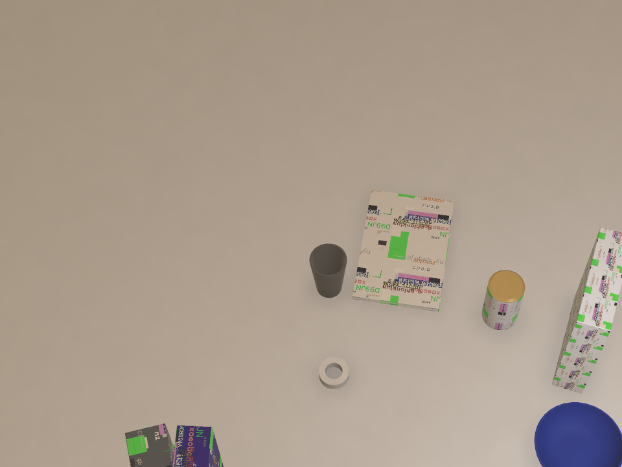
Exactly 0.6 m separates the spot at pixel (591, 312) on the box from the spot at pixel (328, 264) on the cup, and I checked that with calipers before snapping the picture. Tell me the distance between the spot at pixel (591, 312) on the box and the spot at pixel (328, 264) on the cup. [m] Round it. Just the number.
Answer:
0.6
